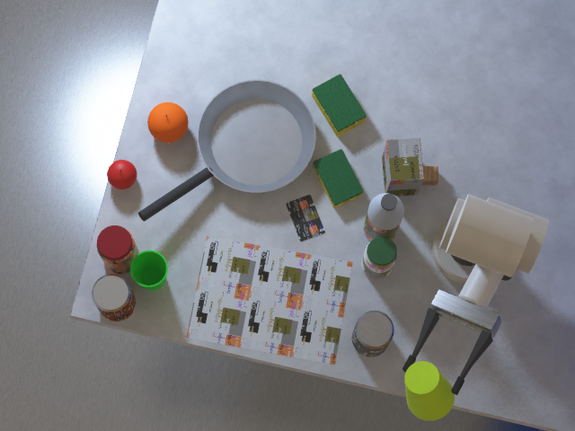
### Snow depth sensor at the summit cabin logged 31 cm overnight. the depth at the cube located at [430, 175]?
~263 cm

